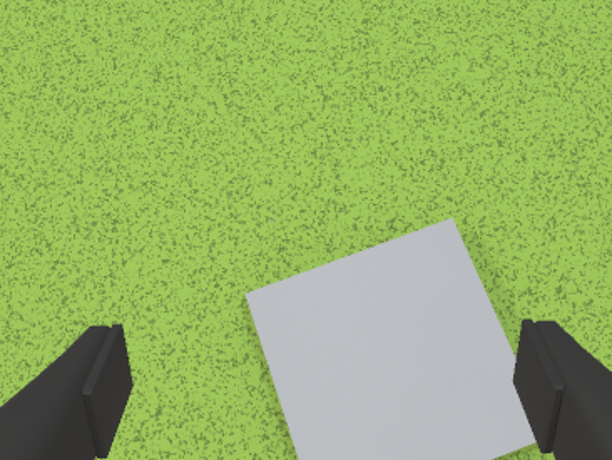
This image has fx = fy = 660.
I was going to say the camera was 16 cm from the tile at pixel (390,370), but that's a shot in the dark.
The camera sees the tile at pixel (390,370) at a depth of 19 cm.
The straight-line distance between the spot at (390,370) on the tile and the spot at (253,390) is 4 cm.
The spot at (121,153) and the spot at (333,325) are 10 cm apart.
